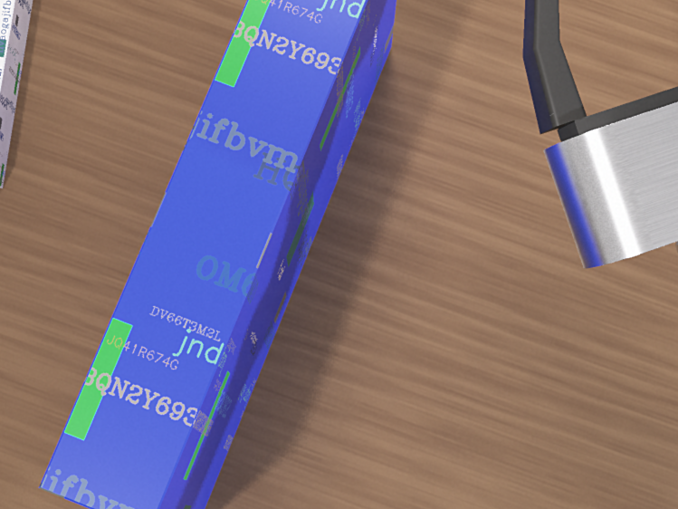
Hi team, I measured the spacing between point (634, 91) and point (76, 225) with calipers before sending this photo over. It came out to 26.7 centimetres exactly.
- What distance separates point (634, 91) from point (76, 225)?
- 26.7 centimetres
